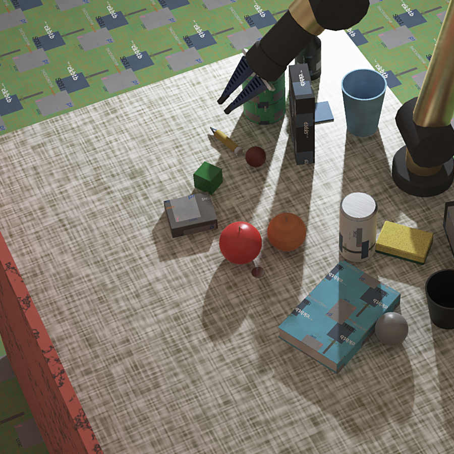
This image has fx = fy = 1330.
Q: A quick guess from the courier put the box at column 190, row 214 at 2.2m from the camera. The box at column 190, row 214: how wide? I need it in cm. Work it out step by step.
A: Distance ~ 241.8 cm
Edge pixels: (167, 219), (213, 209)
Size in pixels = sqrt((213 - 167)**2 + (219 - 209)**2) = 47 px
Actual size = distance * size in pixels / focal length = 241.8 * 47 / 1330 = 8.5 cm
